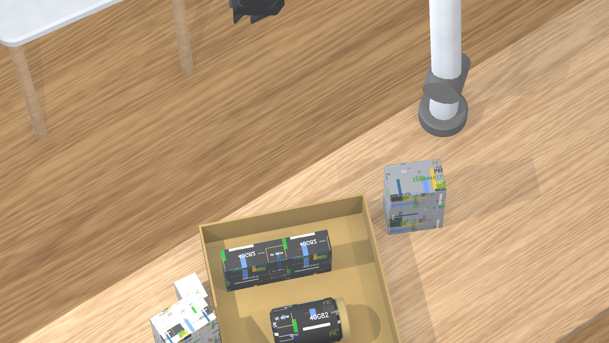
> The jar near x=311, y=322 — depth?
3.22 meters.
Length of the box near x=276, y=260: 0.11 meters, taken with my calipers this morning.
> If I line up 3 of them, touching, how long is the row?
0.33 meters.
